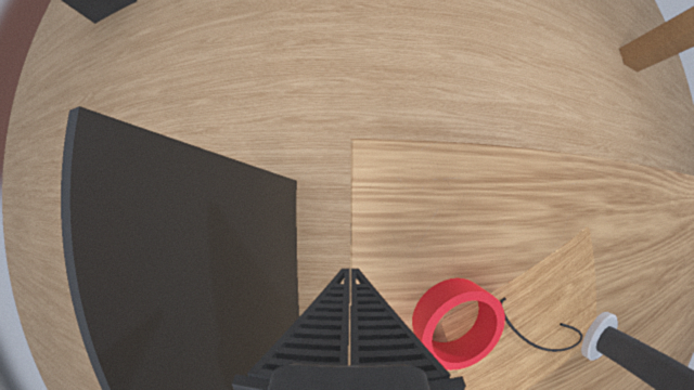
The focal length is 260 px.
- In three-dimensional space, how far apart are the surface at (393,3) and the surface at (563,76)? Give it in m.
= 1.104
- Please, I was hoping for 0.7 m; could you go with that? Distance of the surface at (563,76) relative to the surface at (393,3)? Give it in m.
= 1.104
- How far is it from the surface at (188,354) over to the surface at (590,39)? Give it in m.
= 2.581
